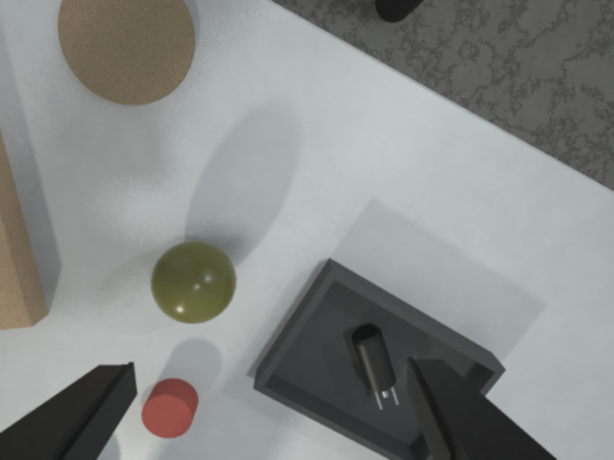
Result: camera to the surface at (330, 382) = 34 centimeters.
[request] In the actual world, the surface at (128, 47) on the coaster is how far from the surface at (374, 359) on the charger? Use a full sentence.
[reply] Going straight from the surface at (128, 47) on the coaster to the surface at (374, 359) on the charger covers 25.7 centimeters.
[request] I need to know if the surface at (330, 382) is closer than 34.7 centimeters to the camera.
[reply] Yes
